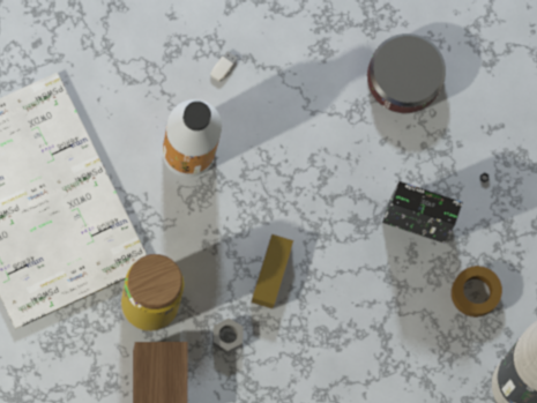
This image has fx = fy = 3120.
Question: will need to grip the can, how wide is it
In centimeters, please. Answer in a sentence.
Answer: It measures about 9 centimeters.

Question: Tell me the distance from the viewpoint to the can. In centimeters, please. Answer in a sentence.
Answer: The can sits about 347 centimeters away.

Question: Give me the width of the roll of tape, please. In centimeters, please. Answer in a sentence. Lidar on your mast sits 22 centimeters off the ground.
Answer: I'd estimate 6 centimeters.

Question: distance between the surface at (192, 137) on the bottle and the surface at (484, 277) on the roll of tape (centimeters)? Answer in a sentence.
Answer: I'd say 37 centimeters.

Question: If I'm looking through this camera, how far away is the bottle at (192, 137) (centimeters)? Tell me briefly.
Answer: 336 centimeters.

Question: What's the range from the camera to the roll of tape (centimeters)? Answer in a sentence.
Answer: It's roughly 345 centimeters from the lens.

